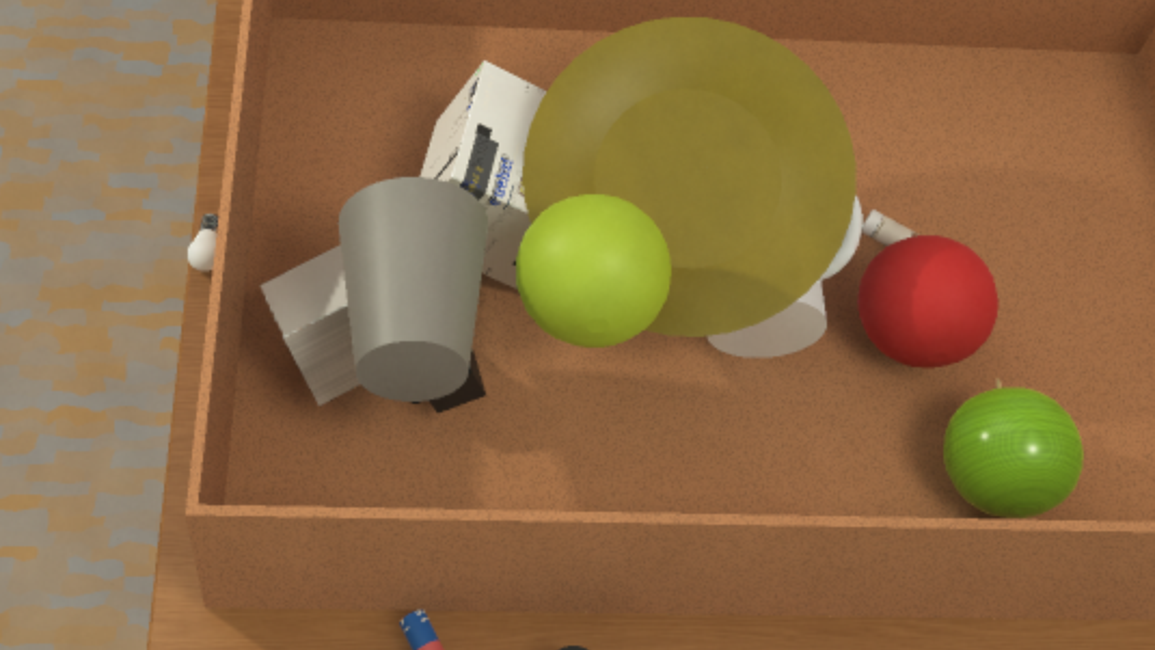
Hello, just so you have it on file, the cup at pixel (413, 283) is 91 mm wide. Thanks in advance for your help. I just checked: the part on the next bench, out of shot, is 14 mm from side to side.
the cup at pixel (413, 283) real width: 91 mm
